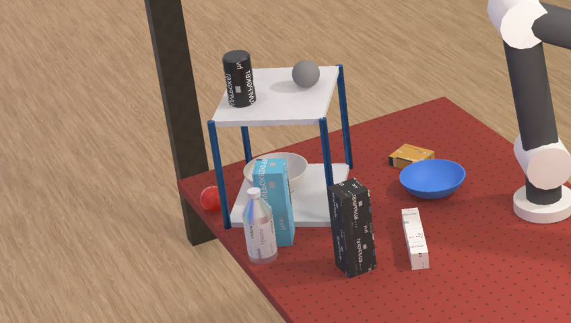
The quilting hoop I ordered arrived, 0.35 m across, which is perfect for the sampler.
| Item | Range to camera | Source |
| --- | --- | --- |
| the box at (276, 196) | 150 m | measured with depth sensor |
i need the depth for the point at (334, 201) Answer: 2.74 m
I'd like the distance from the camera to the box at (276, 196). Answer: It looks closer to 2.89 m, so I'd double-check that 150 m.
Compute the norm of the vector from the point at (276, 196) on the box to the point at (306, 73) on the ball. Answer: 0.31 m
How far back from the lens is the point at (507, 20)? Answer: 2.67 m
